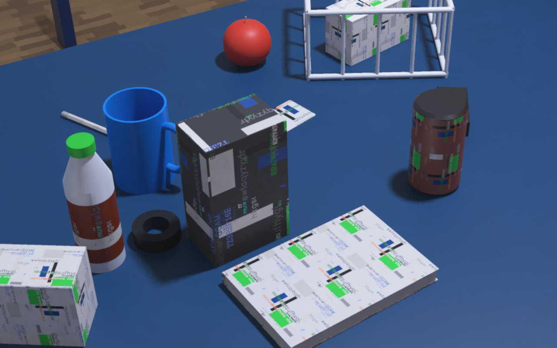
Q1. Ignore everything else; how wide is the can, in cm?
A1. 6.4cm

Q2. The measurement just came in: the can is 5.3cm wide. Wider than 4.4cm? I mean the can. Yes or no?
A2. yes

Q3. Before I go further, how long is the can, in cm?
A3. 11.1cm

